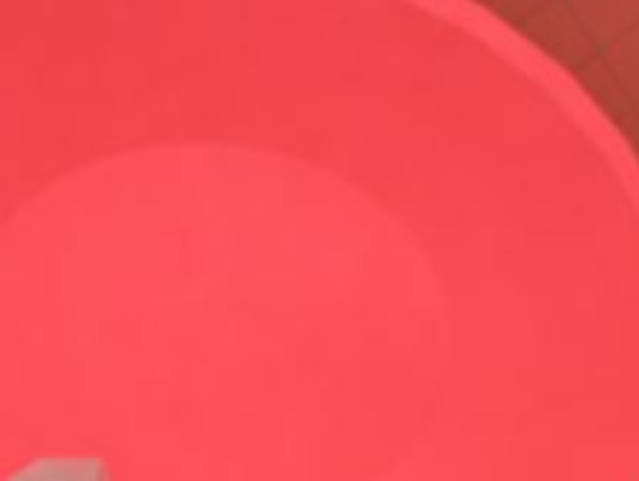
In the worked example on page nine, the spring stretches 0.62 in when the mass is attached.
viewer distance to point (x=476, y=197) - 4.6 in
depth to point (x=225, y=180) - 4.8 in
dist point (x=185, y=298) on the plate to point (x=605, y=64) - 3.1 in
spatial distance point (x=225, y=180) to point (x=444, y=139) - 1.4 in
